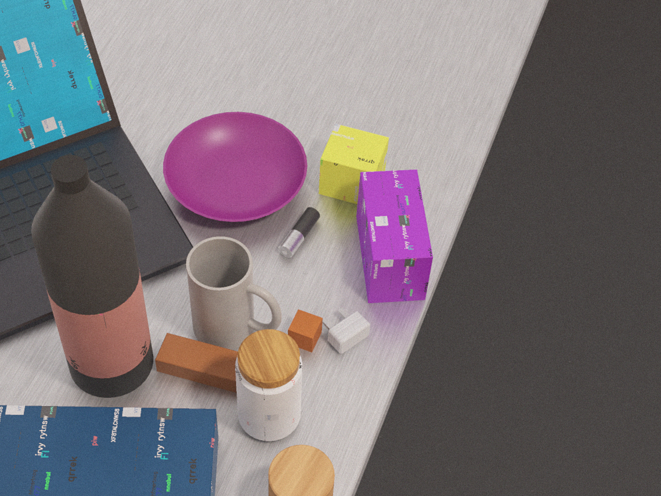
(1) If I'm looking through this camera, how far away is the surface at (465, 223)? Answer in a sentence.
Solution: Measured from the camera, the surface at (465, 223) is 227.2 cm away.
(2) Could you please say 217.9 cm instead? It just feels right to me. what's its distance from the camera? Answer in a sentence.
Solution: Seen from the camera, the surface at (465, 223) lies at a depth of 227.2 cm.
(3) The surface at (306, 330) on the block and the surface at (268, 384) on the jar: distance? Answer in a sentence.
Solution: The direct distance between the surface at (306, 330) on the block and the surface at (268, 384) on the jar works out to 14.8 cm.
